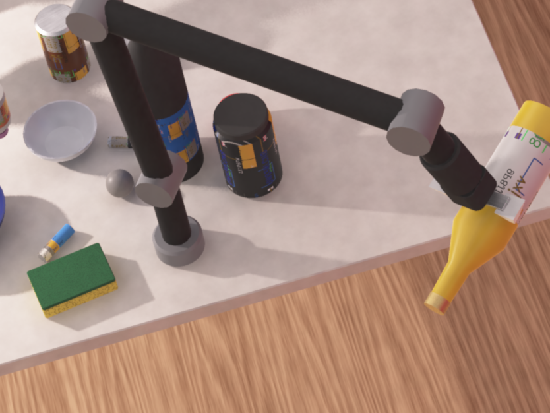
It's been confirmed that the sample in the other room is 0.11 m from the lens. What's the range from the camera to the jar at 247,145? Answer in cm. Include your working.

True size: about 8.5 cm
Opposite edges: (218, 151), (276, 139)
Apparent size = sqrt((276 - 218)^2 + (151 - 139)^2) = 59 px
Focal length: about 2110 px
Depth = focal length * true size / apparent size = 2110 * 8.5 / 59 = 304.0 cm
